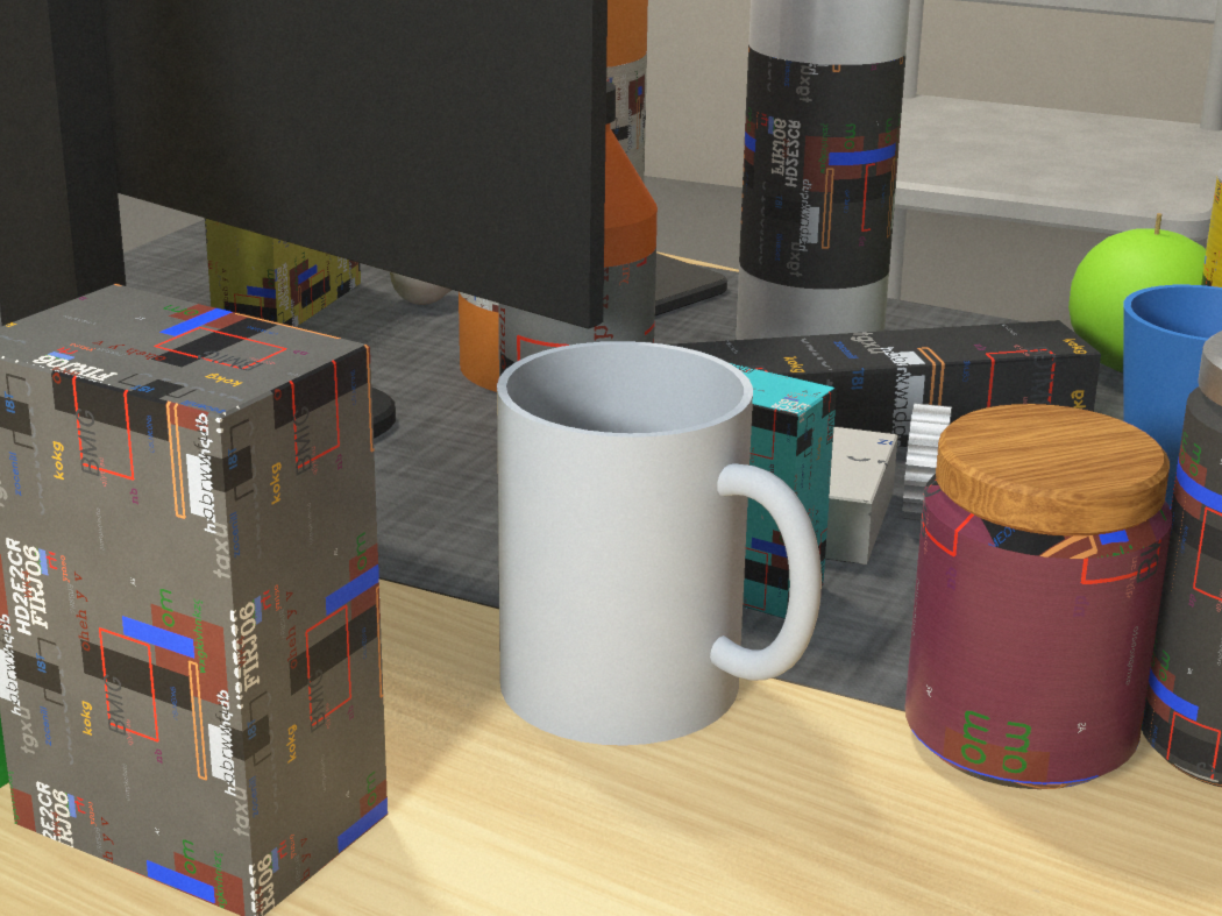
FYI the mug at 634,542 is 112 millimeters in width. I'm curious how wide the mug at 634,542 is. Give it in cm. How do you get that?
Actual size = 11.2 cm (as stated)
So the width is 11.2 cm.
